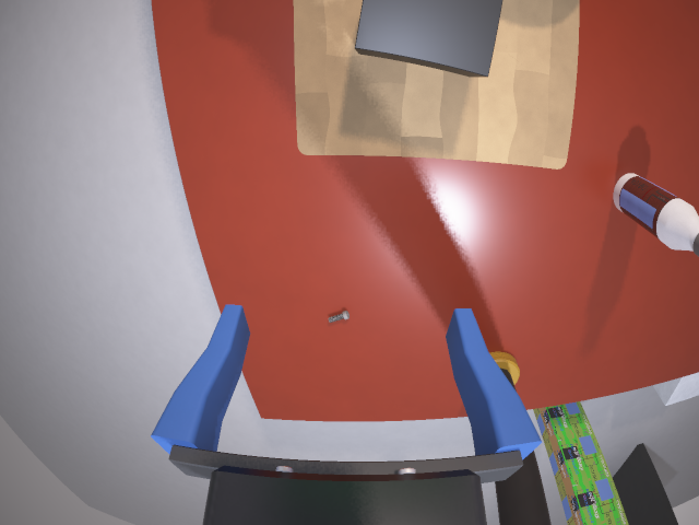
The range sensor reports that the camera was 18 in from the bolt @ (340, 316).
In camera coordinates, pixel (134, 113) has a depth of 37 in.
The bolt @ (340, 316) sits 18 in from the camera.
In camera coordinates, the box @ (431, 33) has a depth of 10 in.
